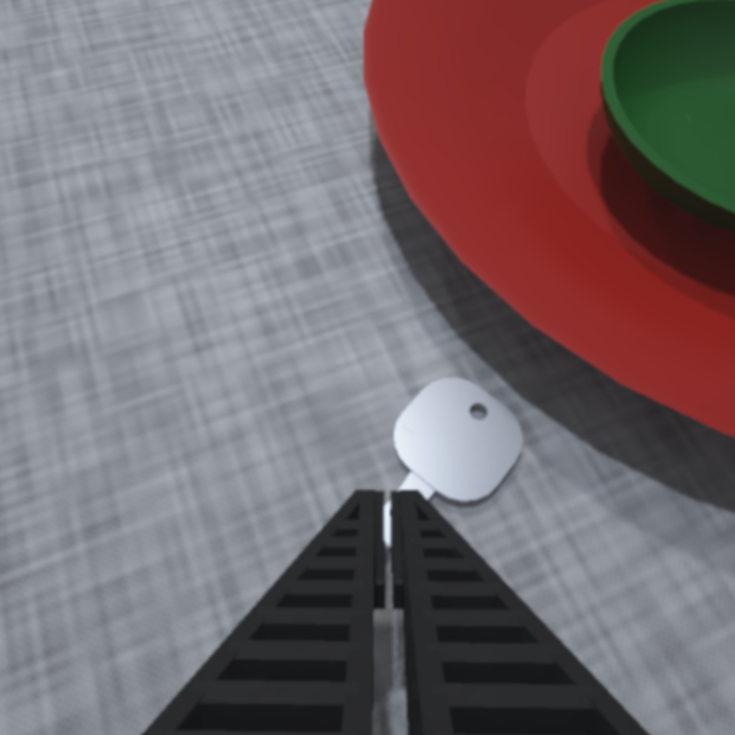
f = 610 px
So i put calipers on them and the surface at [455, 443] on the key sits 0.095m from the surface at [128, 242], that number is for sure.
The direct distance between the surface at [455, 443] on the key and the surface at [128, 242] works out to 0.095m.
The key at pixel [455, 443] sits 0.129m from the camera.
